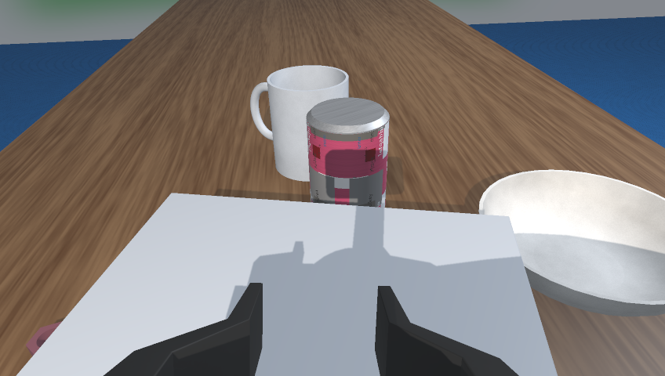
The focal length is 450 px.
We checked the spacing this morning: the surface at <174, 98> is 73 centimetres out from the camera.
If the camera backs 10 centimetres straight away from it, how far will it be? 83 centimetres
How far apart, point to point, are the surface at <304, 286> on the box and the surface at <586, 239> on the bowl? ~28.5 centimetres
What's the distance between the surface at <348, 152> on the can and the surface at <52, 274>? ~27.1 centimetres
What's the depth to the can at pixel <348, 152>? ~33.4 centimetres
